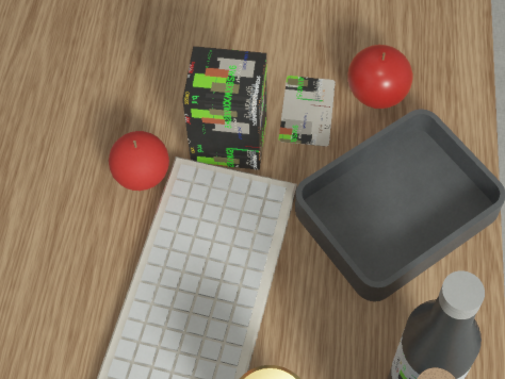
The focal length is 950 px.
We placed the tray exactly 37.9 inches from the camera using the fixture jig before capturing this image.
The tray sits 37.9 inches from the camera.
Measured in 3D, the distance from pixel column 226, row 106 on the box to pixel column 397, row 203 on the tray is 8.3 inches.
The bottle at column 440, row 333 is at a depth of 27.9 inches.
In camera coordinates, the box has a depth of 35.2 inches.
